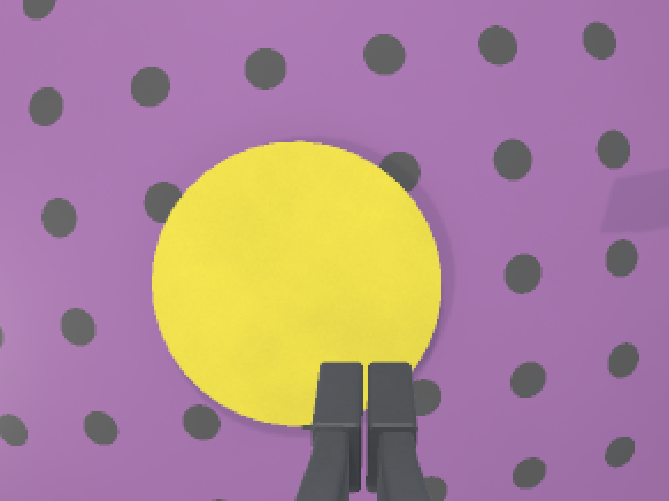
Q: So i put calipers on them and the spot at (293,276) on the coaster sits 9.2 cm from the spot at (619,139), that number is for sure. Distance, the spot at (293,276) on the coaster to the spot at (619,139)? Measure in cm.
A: 9.2 cm
